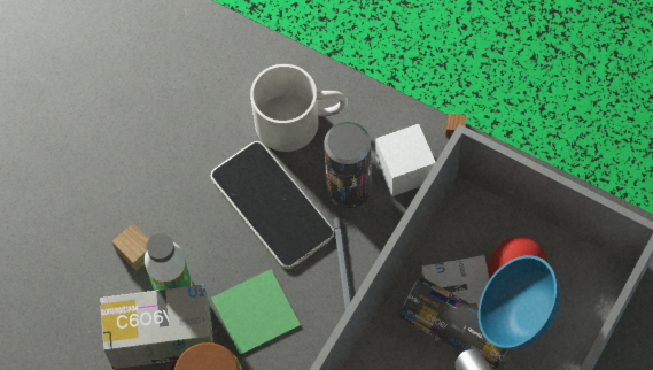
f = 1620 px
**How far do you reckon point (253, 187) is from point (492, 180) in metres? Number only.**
0.29

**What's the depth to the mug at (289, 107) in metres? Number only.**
1.99

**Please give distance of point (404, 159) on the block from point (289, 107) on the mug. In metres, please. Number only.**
0.18

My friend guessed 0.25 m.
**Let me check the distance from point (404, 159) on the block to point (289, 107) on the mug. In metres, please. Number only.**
0.18

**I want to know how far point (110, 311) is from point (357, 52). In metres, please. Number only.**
1.3

